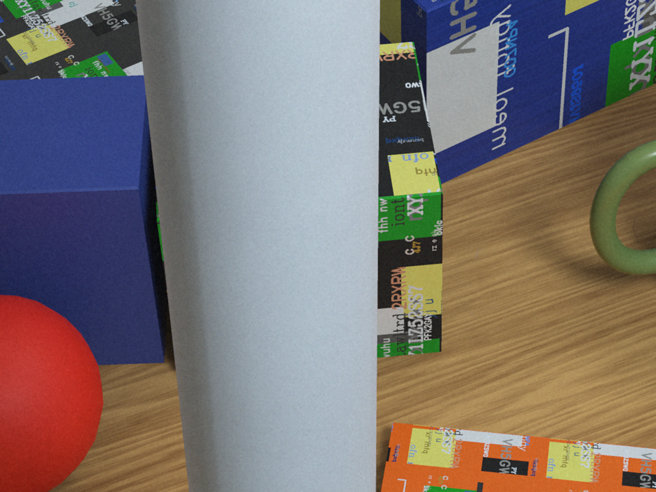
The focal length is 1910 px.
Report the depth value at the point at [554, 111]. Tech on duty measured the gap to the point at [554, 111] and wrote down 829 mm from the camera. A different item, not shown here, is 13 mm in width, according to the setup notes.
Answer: 829 mm
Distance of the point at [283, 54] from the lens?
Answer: 322 mm
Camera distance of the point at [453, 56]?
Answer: 770 mm
